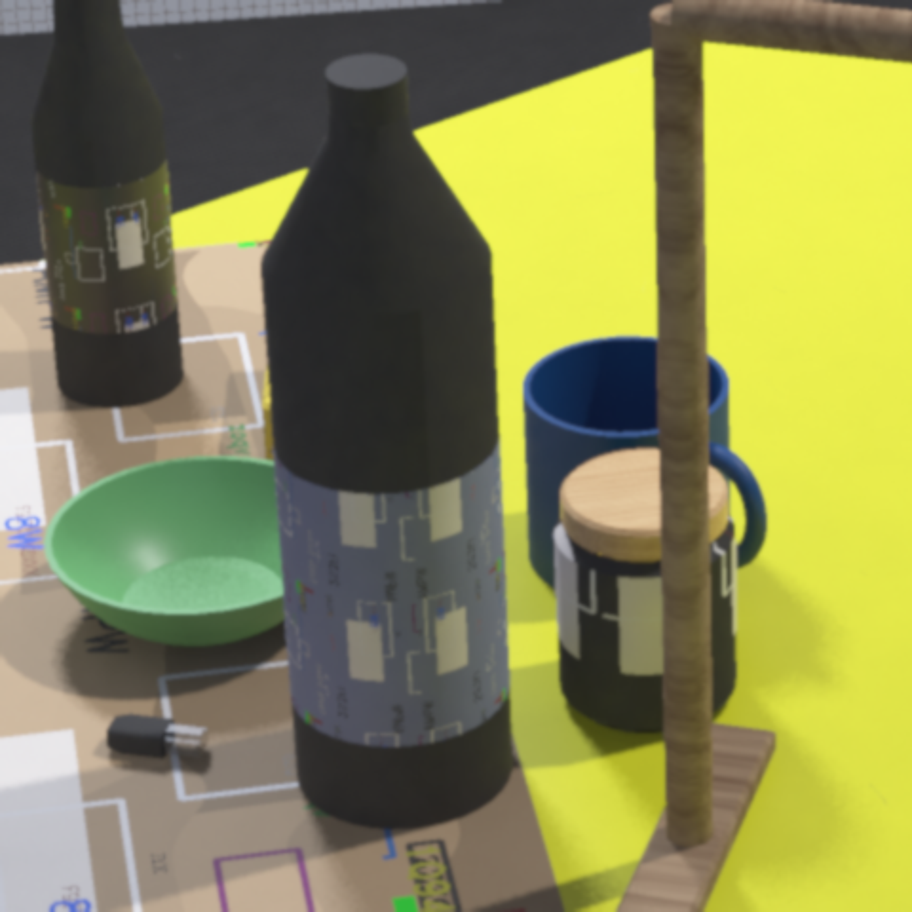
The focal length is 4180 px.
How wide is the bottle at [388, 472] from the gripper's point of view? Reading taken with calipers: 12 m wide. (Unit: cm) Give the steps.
12 m can't be right, so I'll go by the picture.
Distance from the camera ≈ 160.6 cm
Endpoints: (273, 447), (499, 437)
Span in pixels = √((499 − 273)² + (447 − 437)²) = 226 px
Real span = distance from the camera × span in pixels / focal length = 160.6 × 226 / 4180 = 8.7 cm
